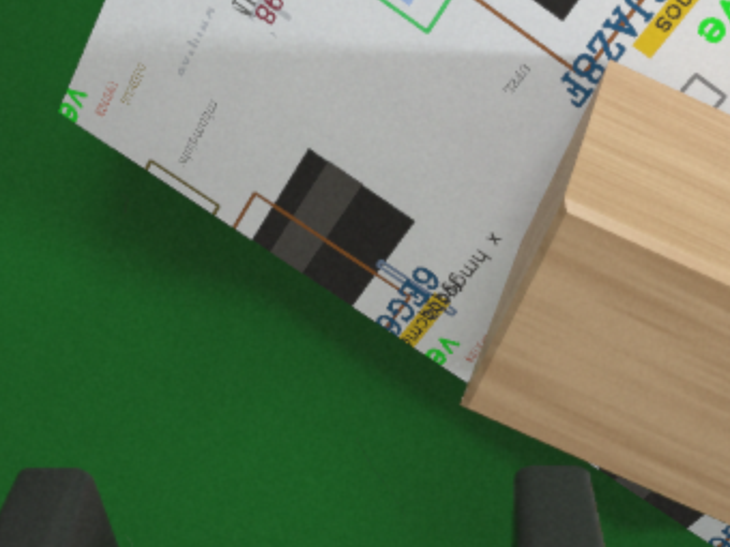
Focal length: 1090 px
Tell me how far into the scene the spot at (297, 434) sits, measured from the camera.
345 mm
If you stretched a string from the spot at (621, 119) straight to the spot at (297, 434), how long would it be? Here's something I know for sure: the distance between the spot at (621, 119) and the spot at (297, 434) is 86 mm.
86 mm
